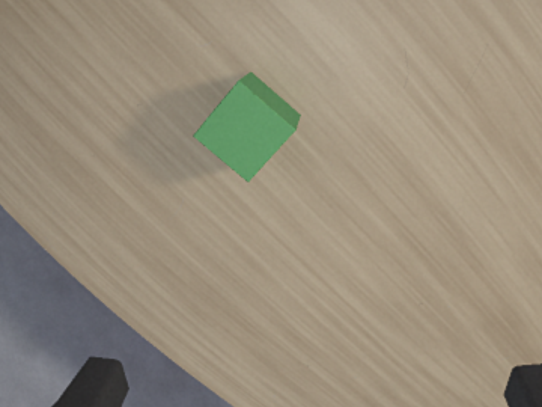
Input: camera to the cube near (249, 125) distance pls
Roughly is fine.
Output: roughly 20 centimeters
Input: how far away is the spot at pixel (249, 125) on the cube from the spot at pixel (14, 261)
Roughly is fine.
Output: roughly 63 centimeters
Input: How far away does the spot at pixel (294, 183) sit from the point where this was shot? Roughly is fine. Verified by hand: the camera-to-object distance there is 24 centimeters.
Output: 24 centimeters
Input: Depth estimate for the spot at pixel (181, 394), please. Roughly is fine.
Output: roughly 76 centimeters
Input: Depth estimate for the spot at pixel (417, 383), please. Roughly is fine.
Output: roughly 28 centimeters
